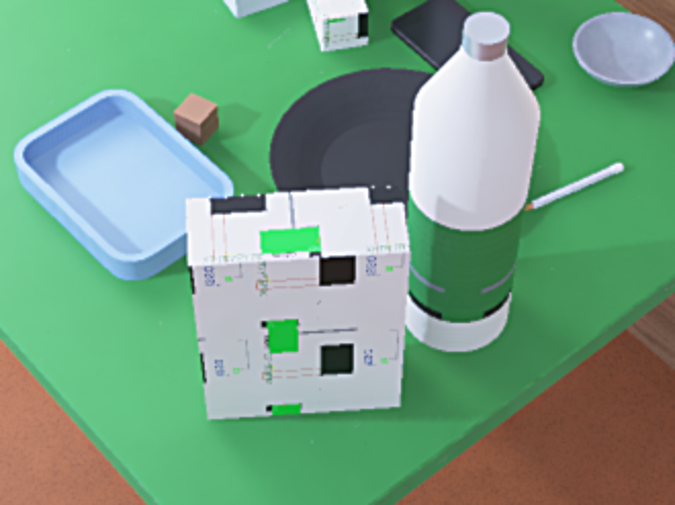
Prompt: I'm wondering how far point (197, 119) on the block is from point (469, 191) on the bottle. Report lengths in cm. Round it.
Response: I'd say 36 centimeters.

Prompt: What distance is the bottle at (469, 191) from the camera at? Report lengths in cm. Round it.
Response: Roughly 106 centimeters.

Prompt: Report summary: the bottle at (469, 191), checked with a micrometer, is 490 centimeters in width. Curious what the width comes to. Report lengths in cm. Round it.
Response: It looks closer to 8 centimeters, so I'd double-check that 490 centimeters.

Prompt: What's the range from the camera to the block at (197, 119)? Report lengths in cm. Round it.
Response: Close to 134 centimeters.

